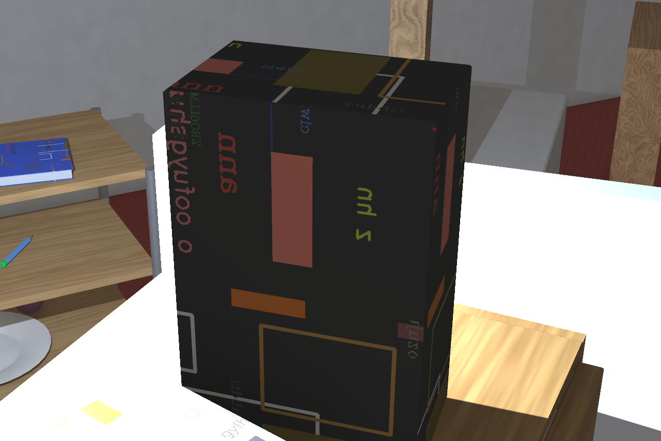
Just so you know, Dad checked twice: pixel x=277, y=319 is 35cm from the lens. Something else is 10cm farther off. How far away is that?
45cm
